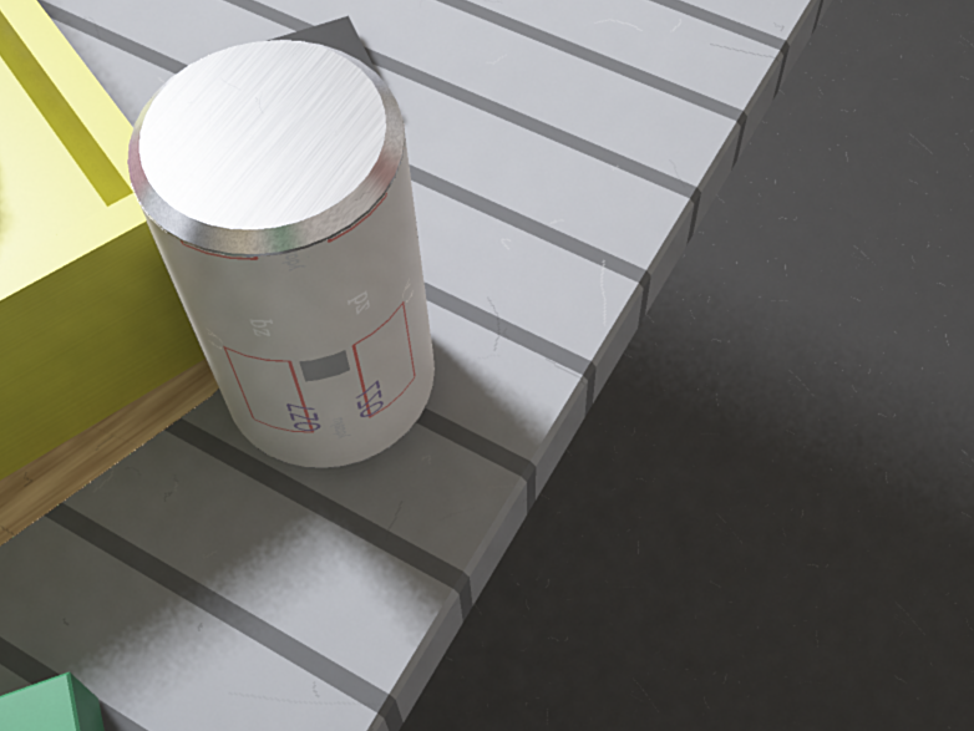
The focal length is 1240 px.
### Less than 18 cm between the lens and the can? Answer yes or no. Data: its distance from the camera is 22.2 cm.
No.

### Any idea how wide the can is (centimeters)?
5 cm wide.

